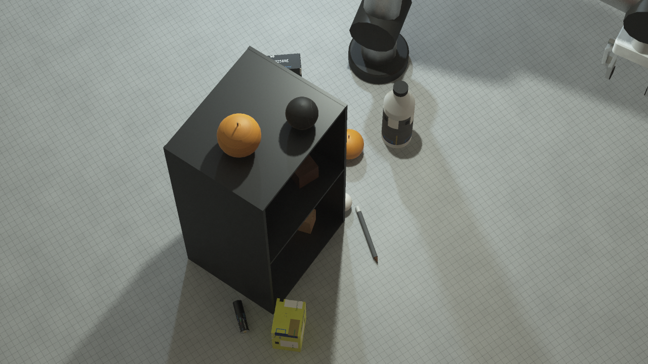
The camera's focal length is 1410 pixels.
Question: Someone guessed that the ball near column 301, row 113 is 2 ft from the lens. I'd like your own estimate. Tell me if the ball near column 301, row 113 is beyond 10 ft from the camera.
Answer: No.

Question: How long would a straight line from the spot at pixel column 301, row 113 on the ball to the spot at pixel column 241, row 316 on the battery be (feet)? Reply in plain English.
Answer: The straight-line distance between the spot at pixel column 301, row 113 on the ball and the spot at pixel column 241, row 316 on the battery is 2 ft.

